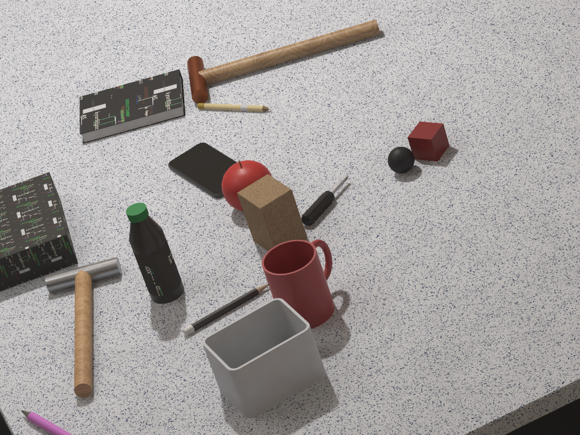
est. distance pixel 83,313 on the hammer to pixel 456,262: 1.8 ft
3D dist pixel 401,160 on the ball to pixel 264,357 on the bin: 1.7 ft
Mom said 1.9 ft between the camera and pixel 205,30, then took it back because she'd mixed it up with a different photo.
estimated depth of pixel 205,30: 13.5 ft
